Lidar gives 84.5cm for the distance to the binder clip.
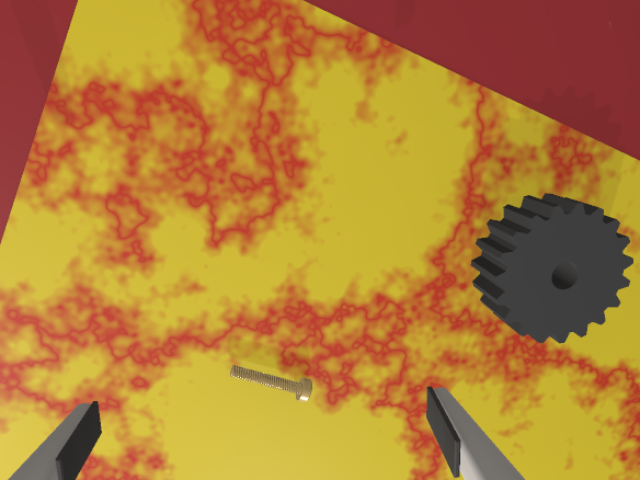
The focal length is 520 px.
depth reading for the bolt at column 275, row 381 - 21.6cm
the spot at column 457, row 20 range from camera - 19.6cm
